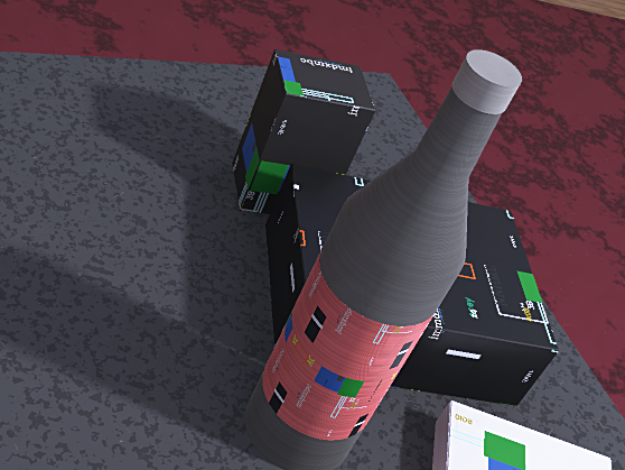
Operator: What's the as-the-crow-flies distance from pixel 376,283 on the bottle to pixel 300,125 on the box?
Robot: Approx. 25.9 centimeters.
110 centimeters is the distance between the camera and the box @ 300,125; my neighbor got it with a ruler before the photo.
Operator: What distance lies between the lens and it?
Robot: 110 centimeters.
